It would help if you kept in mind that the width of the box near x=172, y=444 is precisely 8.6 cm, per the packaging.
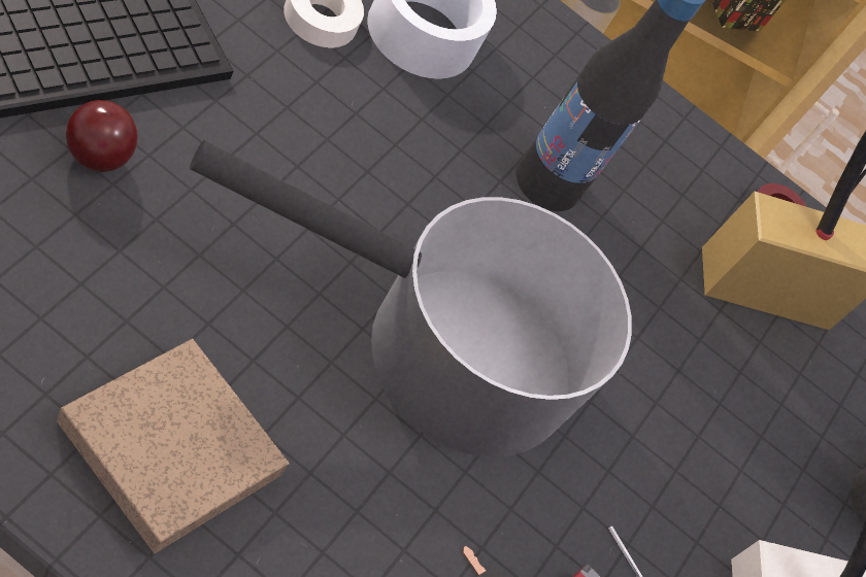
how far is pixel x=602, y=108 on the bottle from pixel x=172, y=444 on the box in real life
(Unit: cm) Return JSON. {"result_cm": 32.3}
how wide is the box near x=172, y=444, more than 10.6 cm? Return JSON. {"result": false}
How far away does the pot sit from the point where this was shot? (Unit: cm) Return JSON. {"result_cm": 82.3}
